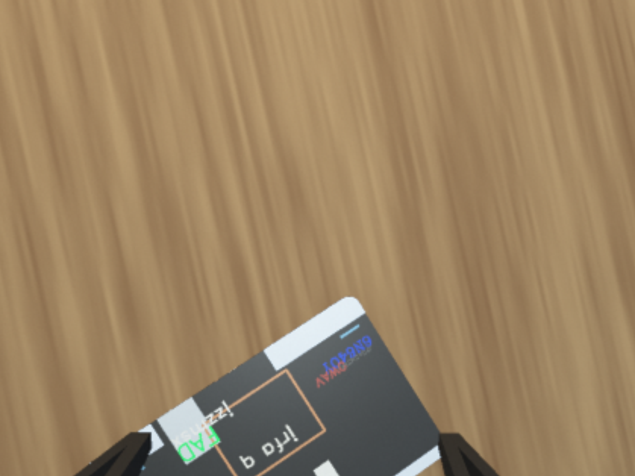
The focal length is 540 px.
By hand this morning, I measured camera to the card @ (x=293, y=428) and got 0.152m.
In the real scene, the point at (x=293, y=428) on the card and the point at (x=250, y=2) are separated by 0.121m, point to point.
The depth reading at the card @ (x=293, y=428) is 0.152m.
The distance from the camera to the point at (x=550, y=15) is 0.163m.
